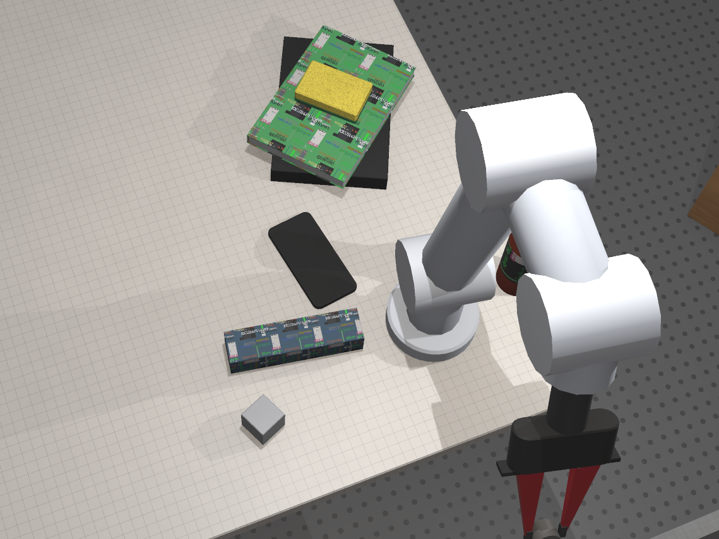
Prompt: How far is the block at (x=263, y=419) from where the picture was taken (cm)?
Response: Around 160 centimetres.

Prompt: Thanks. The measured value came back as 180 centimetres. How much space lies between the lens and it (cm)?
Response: 180 centimetres.

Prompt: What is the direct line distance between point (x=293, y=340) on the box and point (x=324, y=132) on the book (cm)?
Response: Around 38 centimetres.

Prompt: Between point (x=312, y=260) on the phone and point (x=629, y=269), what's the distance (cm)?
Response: Around 78 centimetres.

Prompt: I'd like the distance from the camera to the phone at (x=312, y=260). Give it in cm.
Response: Around 197 centimetres.

